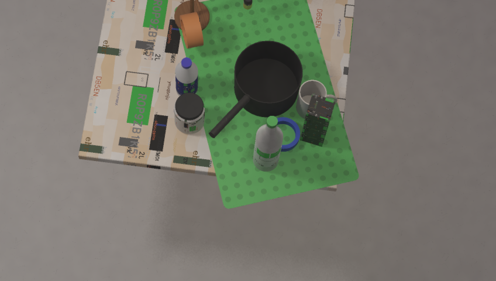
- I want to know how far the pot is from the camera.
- 3.51 m
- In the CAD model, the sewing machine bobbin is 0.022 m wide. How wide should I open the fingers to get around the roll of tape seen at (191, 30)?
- 0.05 m
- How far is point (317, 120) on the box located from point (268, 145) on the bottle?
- 0.16 m
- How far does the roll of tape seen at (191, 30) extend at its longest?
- 0.1 m
